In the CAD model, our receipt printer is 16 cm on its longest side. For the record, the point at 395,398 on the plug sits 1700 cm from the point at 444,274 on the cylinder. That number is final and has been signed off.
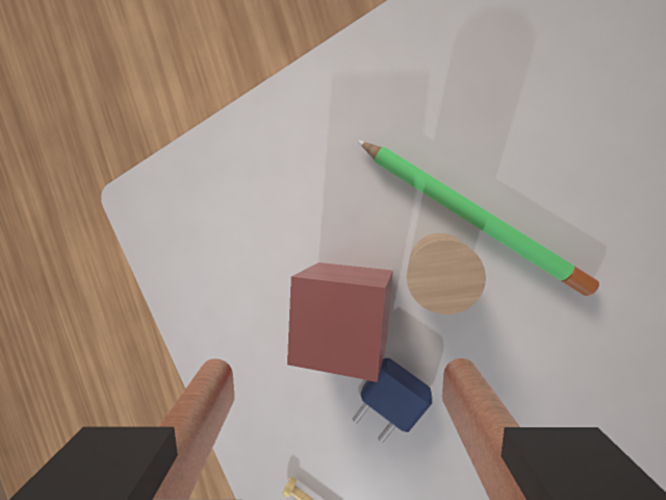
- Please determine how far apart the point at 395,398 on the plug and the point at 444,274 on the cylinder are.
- I think there's been a mix-up: it looks like 9 cm, not 1700 cm.
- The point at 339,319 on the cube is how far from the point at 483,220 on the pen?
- 9 cm
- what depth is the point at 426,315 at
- 20 cm
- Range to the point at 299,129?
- 20 cm
